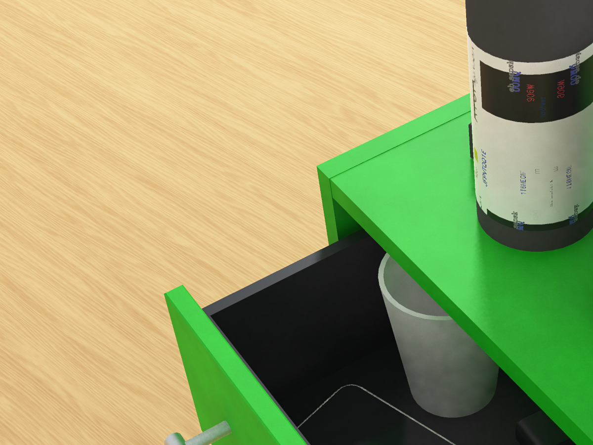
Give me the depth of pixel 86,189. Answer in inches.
Approximately 50.3 inches.
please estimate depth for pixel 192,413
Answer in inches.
Approximately 41.7 inches.
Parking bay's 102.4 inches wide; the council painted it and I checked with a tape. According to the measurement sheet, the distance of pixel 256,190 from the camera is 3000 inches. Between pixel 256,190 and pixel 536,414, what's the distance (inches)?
Approximately 20 inches.
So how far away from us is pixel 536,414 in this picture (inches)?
Approximately 31.1 inches.
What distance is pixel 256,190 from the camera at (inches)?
Roughly 49 inches. The 3000 inches figure must have the wrong number or unit.
